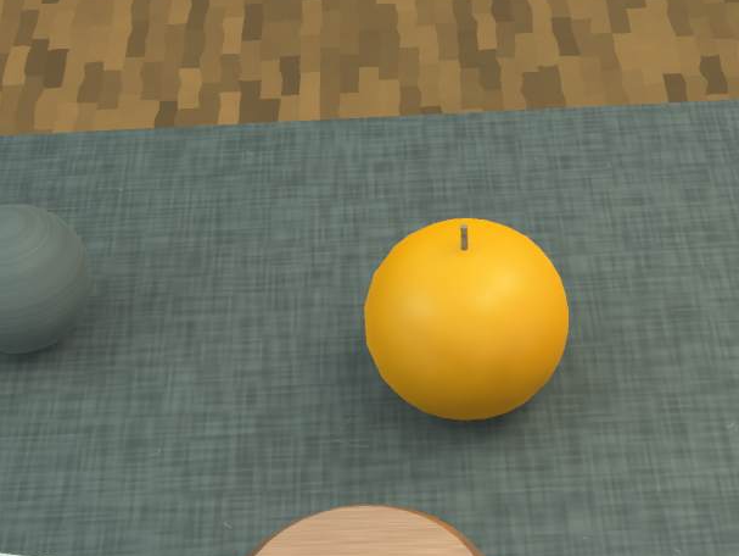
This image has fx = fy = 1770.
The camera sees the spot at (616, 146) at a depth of 76.6 cm.
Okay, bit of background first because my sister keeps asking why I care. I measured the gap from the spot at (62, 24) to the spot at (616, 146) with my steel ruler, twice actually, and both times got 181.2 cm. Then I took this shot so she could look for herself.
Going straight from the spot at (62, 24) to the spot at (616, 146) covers 181.2 cm.
